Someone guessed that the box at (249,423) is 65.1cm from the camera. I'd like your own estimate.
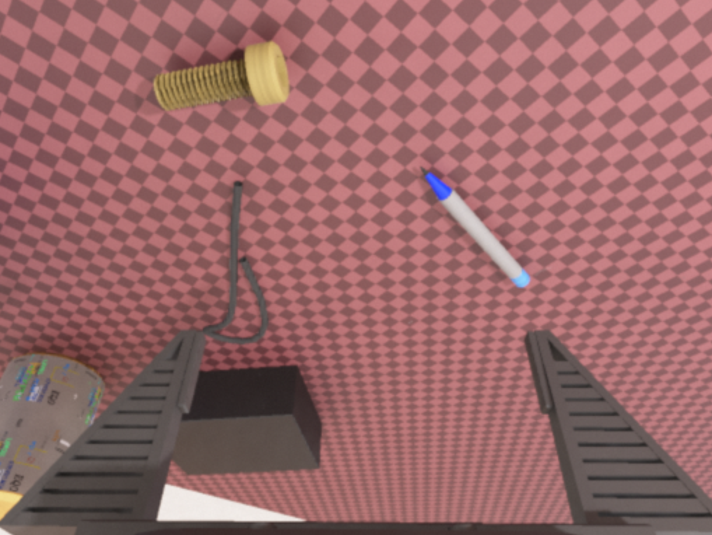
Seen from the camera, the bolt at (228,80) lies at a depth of 22.4cm.
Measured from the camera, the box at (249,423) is 40.5cm away.
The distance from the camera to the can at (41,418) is 38cm.
